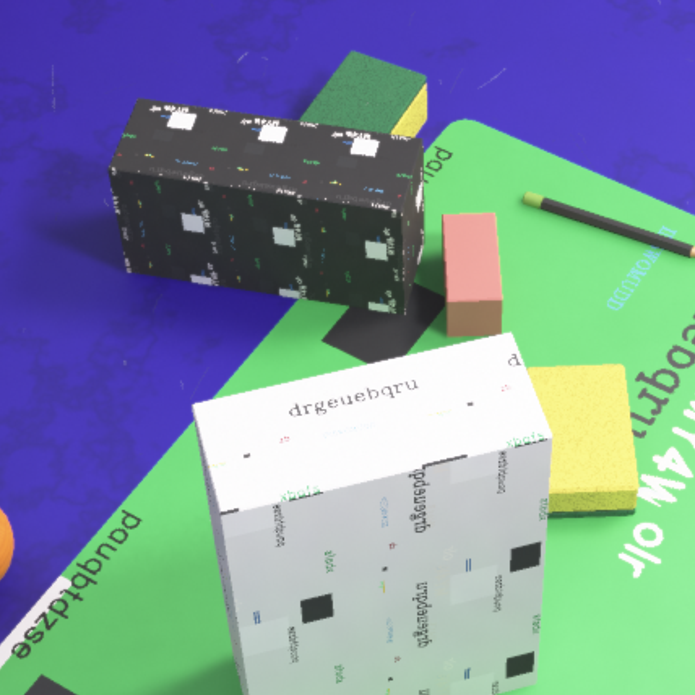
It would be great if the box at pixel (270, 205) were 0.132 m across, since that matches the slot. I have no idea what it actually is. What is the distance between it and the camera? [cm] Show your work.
Physical size ≈ 11.0 cm
Edge pixels: (254, 291), (278, 119)
Size in the image = sqrt((278 - 254)^2 + (291 - 119)^2) = 174 px
Focal length ≈ 2030 px
Depth = focal length * physical size / size in the image = 2030 * 11.0 / 174 = 128.3 cm
